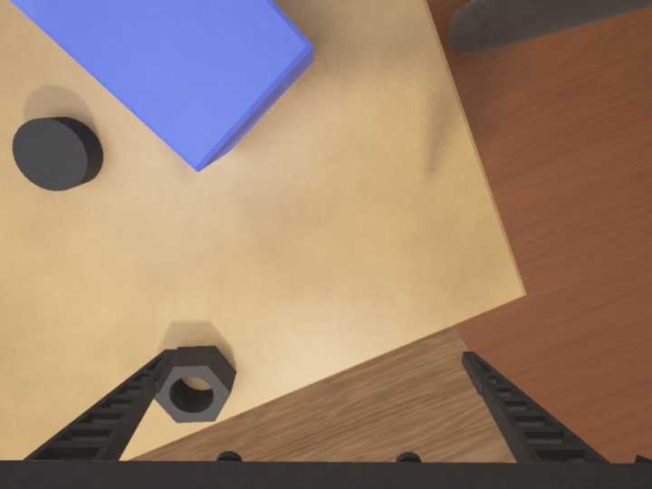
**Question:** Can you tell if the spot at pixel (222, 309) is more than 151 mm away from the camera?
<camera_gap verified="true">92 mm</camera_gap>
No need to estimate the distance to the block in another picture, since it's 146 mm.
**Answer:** no

